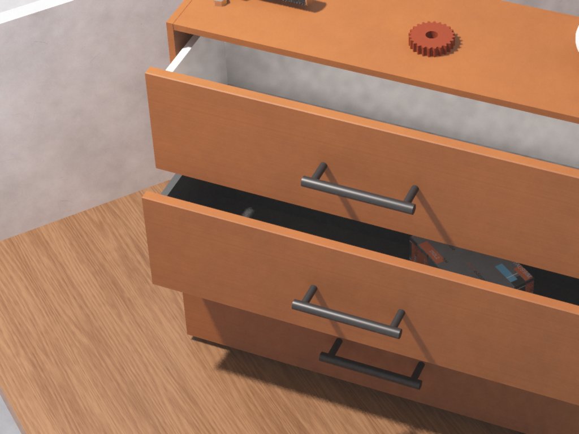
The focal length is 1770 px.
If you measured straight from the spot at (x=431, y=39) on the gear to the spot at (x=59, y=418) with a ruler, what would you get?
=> Approx. 0.62 metres
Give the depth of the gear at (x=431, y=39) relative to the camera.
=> Approx. 1.78 metres
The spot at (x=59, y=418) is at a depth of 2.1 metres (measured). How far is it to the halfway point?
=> 1.05 metres
